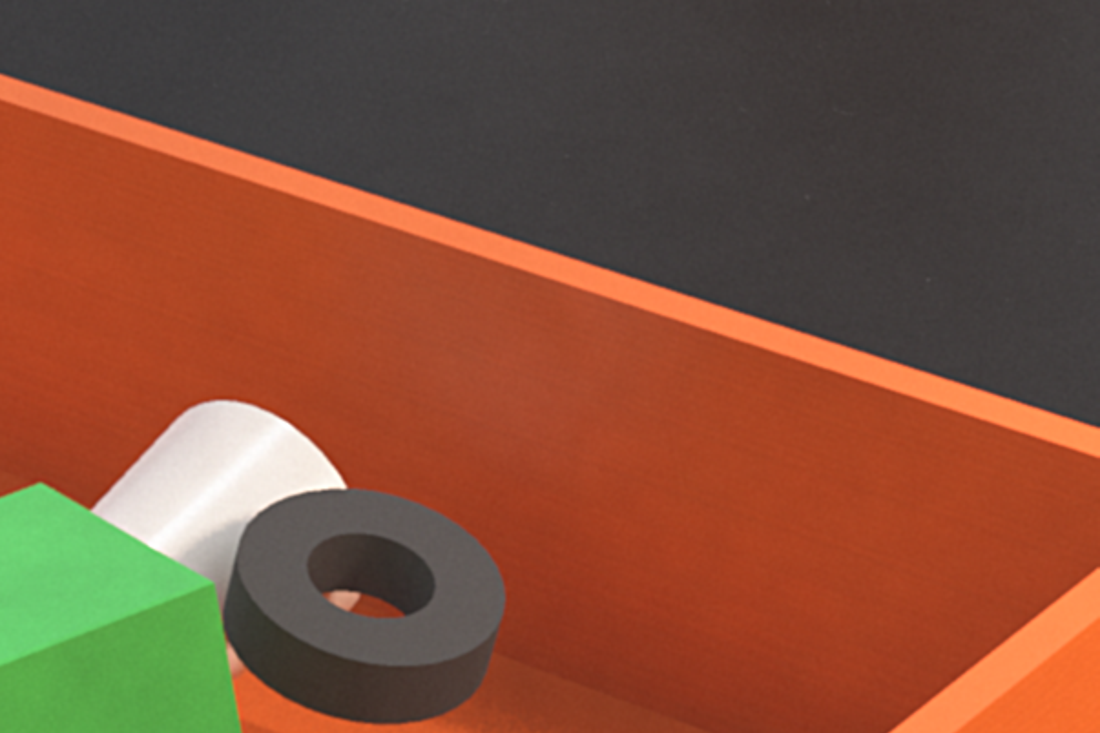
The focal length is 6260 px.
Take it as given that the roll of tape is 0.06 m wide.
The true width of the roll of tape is 0.06 m.
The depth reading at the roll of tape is 1.38 m.
